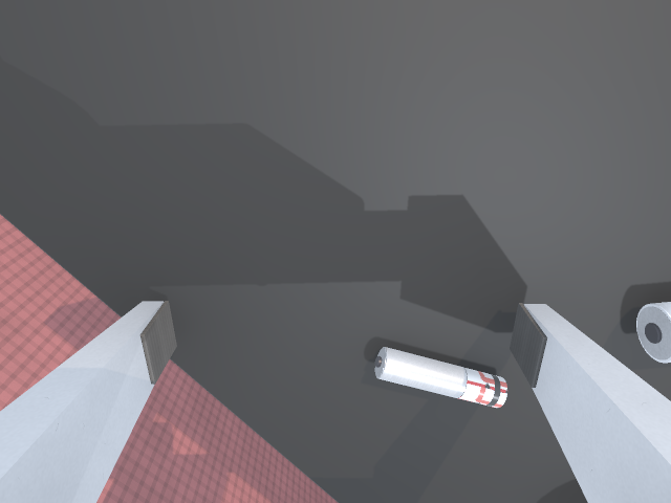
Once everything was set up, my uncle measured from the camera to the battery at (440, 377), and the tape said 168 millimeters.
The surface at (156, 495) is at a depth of 534 millimeters.
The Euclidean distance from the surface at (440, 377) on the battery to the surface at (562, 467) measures 96 millimeters.
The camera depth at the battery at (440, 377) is 168 millimeters.
